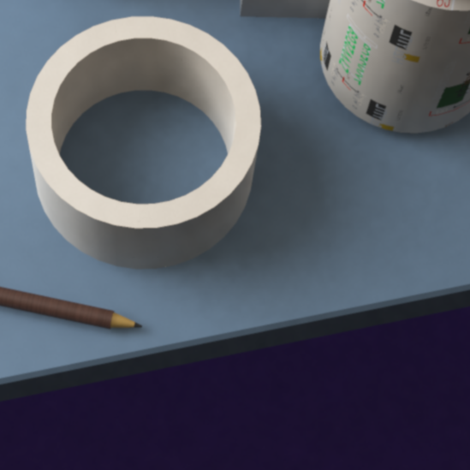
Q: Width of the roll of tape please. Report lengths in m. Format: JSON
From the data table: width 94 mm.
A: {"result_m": 0.094}
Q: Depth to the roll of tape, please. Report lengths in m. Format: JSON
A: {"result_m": 0.626}
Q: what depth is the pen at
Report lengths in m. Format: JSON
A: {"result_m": 0.6}
